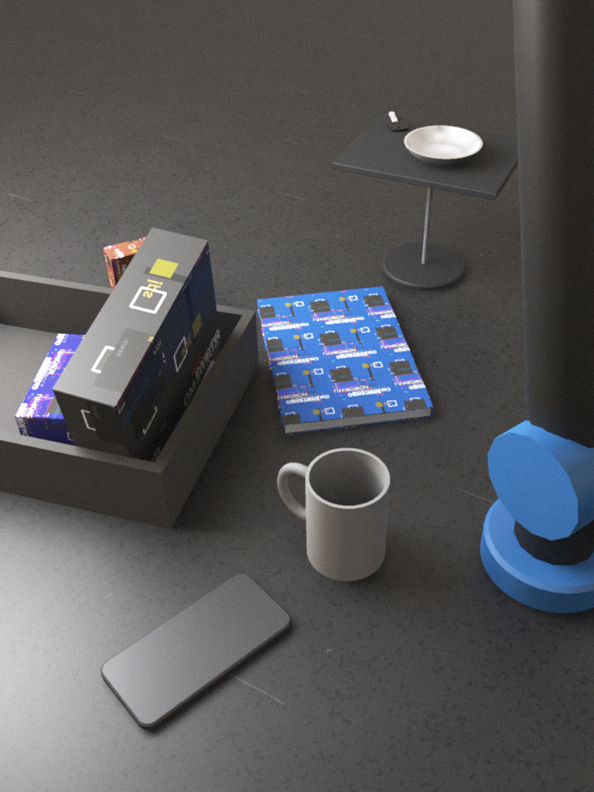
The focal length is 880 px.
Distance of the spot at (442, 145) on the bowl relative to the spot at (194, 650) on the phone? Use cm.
roughly 66.7 centimeters
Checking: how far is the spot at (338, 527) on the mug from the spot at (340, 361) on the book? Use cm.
roughly 30 centimeters
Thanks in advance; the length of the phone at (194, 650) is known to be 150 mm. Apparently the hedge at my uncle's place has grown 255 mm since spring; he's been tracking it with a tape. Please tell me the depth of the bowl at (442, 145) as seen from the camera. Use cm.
roughly 106.4 centimeters
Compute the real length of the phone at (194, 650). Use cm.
15 centimeters
